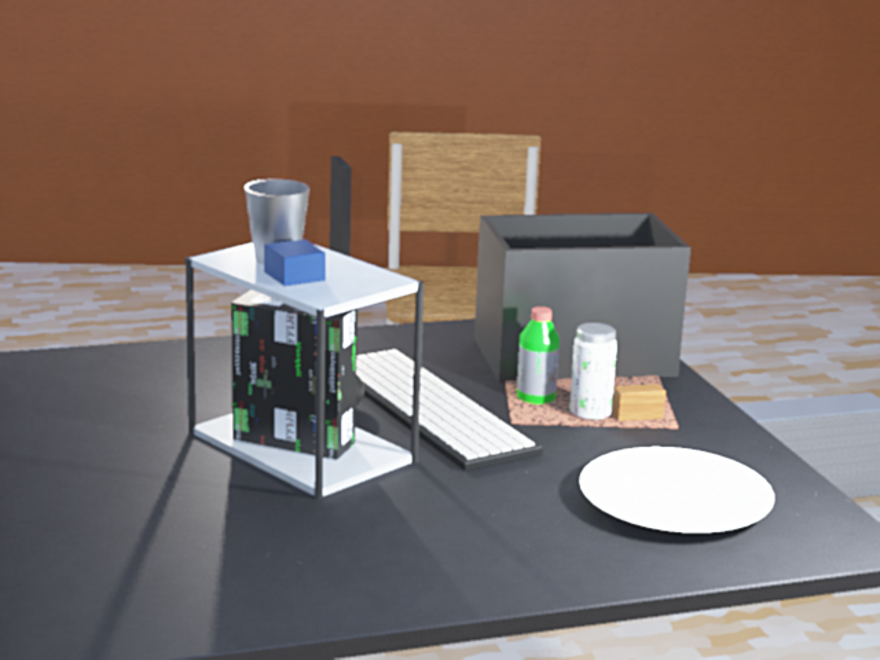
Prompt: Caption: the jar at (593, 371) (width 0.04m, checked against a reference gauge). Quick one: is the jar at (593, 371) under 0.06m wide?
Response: yes

